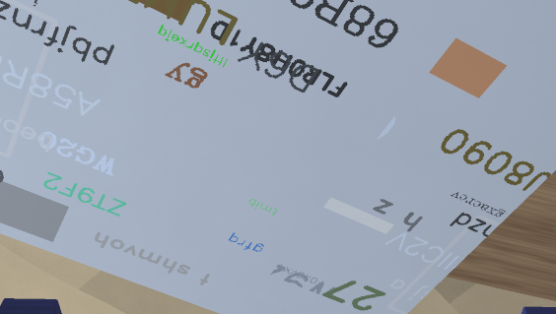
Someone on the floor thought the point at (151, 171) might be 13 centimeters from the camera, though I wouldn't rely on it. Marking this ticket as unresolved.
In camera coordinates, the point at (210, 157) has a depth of 26.7 centimeters.
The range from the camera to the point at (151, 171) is 27.3 centimeters.
